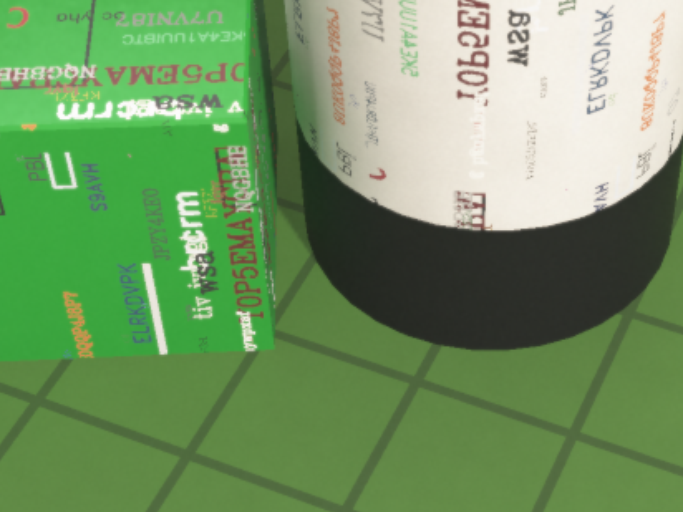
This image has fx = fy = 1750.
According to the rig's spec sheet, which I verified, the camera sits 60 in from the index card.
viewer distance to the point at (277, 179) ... 16.8 in
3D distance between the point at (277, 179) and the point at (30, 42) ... 3.5 in
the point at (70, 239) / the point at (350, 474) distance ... 3 in
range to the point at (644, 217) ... 14.8 in
